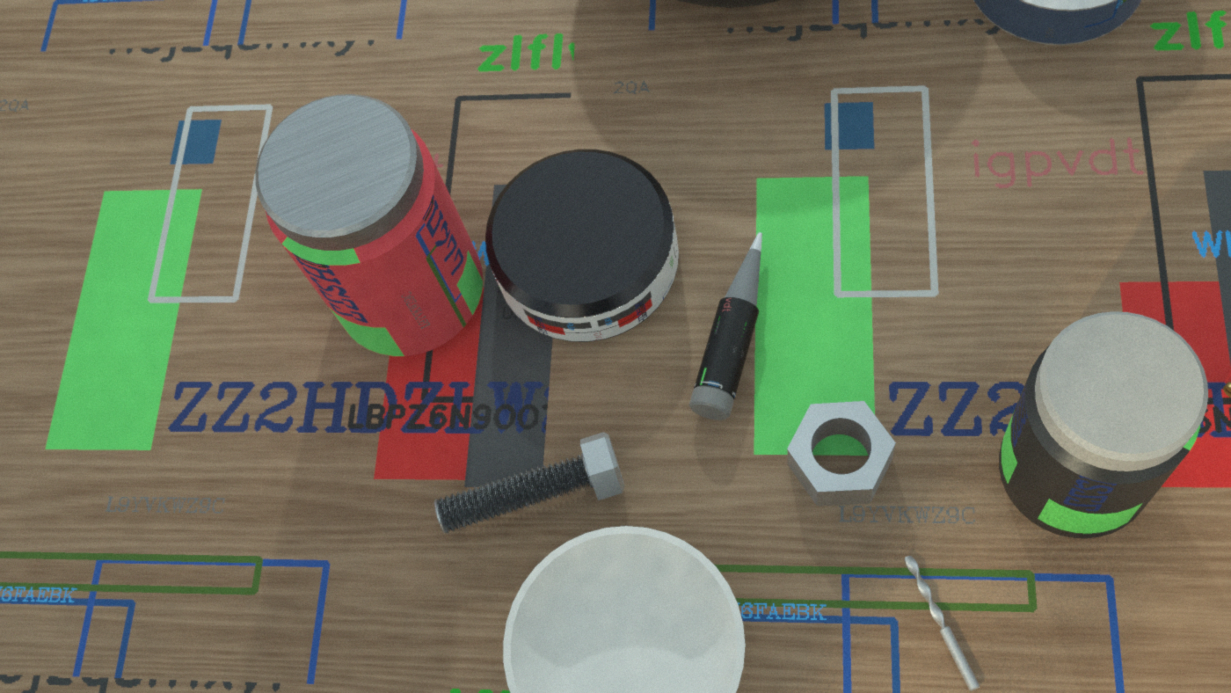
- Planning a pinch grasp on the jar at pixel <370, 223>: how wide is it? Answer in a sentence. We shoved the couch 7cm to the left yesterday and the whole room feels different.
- Edge to edge, the jar at pixel <370, 223> spans 6.8cm.
